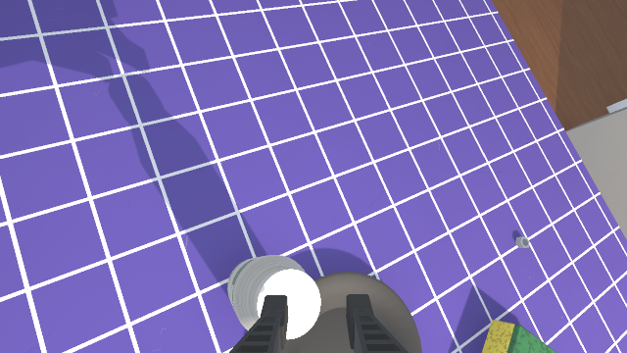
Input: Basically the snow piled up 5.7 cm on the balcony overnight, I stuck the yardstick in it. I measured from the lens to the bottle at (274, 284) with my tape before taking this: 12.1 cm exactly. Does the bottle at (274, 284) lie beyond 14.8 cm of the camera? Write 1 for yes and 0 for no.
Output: 0
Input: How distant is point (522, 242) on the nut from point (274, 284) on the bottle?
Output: ~30.7 cm
